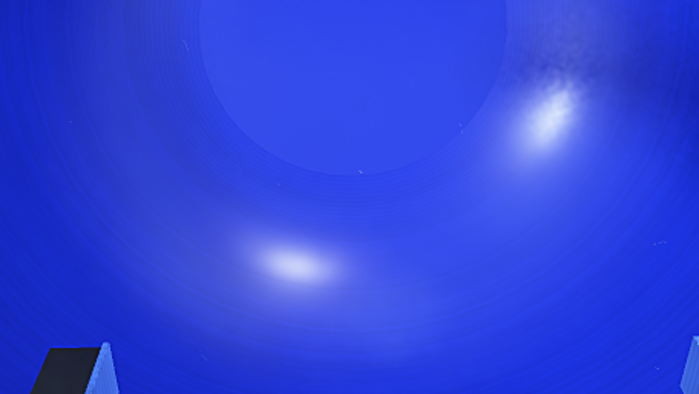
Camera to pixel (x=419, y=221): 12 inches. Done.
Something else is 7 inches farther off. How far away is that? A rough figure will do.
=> 19 inches
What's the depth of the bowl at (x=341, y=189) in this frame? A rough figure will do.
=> 12 inches
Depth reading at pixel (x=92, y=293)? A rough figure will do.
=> 10 inches
